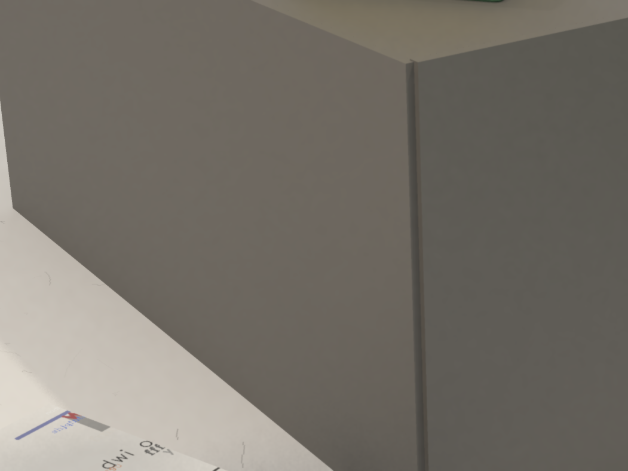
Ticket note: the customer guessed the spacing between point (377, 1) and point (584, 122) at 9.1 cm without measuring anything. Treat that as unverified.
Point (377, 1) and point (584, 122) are 10 cm apart.
